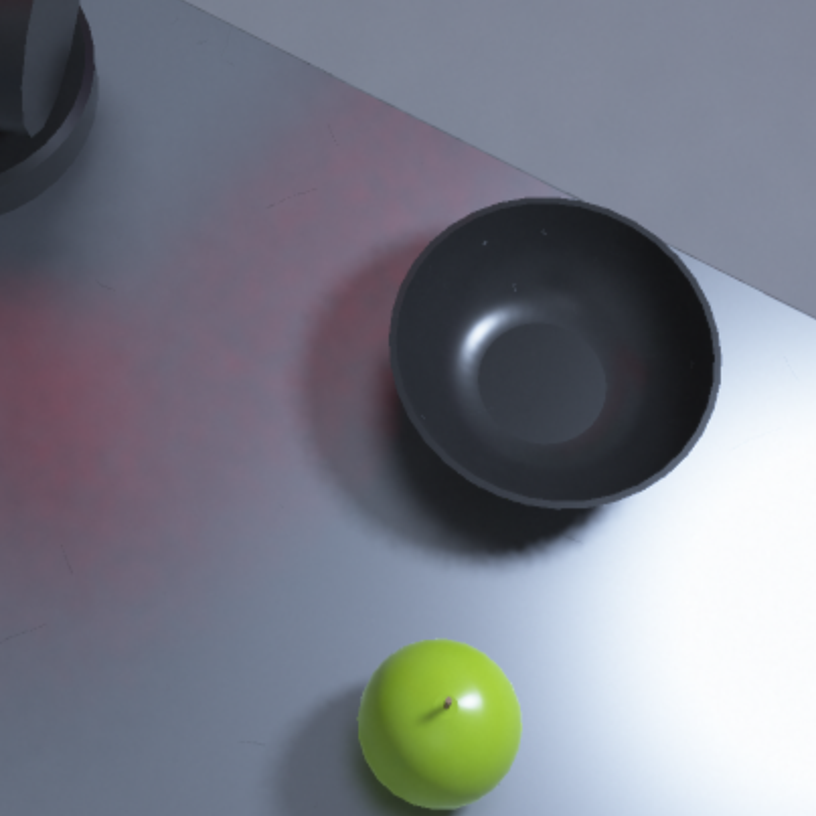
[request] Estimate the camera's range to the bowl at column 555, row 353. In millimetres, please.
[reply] 908
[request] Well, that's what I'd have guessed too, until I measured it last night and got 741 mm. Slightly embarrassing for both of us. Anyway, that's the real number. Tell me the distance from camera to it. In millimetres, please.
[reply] 741
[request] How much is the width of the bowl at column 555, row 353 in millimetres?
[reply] 112
